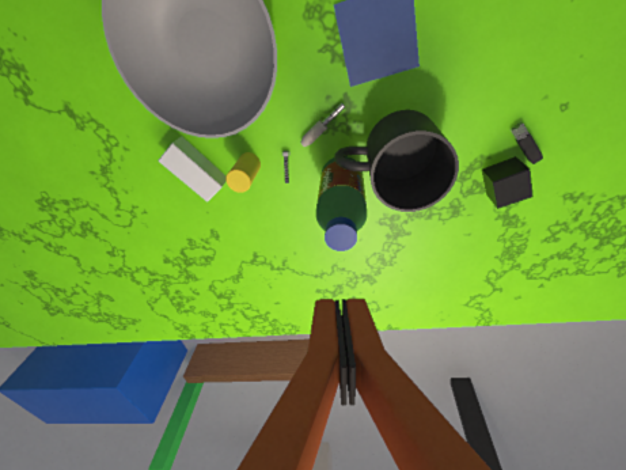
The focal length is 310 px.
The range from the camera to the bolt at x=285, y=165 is 38 centimeters.
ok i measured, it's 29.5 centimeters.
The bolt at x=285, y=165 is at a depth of 29.5 centimeters.
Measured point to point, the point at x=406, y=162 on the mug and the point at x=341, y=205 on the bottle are 10.1 centimeters apart.
